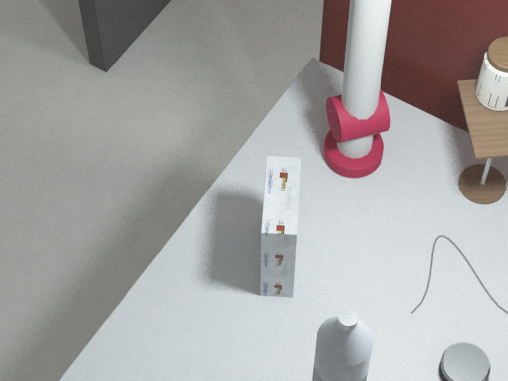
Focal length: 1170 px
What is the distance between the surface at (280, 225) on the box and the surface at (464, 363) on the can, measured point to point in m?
~0.4 meters.
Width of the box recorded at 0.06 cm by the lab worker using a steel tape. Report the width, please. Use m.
About 0.06 meters, going by the photo. Is 0.06 cm a typo?
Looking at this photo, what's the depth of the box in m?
~1.92 meters.
